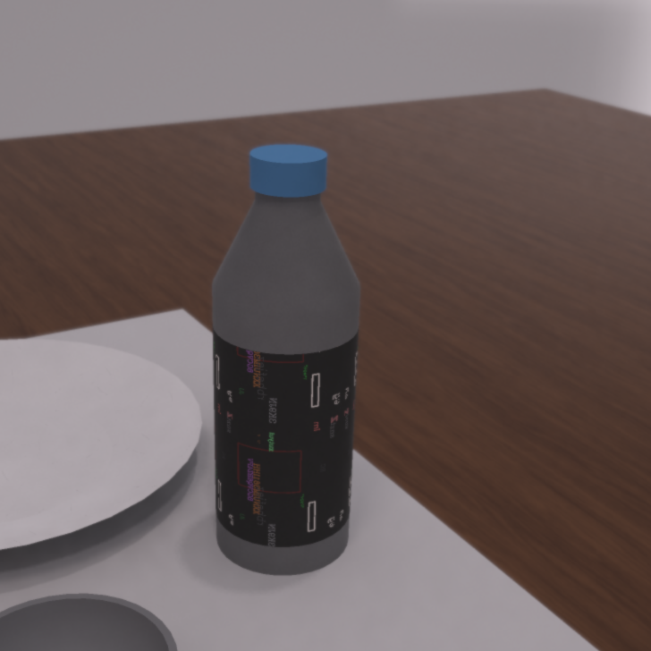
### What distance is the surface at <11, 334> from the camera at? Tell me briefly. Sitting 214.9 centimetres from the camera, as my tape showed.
In camera coordinates, the surface at <11, 334> has a depth of 214.9 centimetres.

